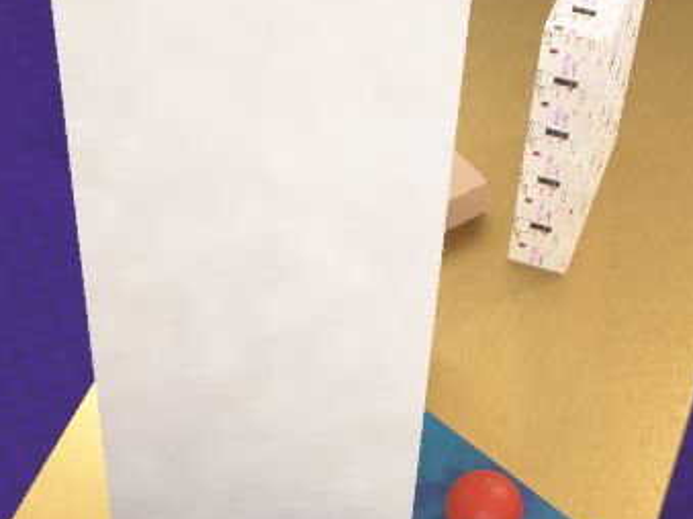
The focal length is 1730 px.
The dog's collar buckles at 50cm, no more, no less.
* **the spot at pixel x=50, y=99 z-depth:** 288.1cm.
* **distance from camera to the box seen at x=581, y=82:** 148.7cm.
